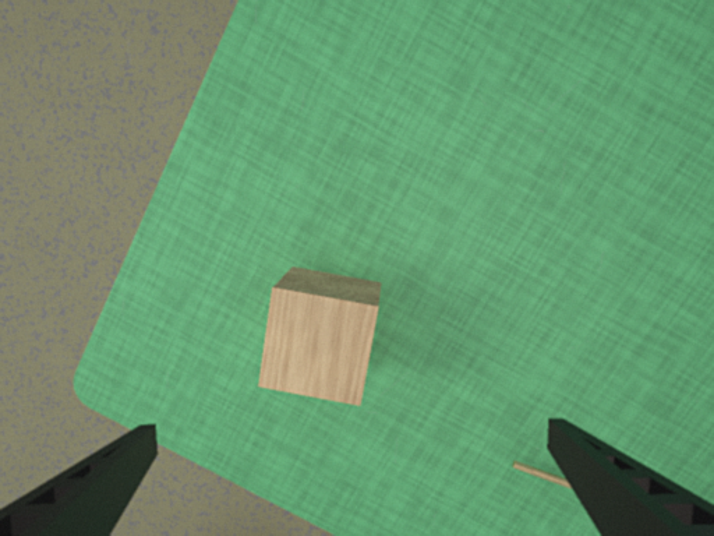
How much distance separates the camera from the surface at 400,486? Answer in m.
0.31 metres
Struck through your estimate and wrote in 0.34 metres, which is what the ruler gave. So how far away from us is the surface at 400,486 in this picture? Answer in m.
0.34 metres
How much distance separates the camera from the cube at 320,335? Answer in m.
0.27 metres
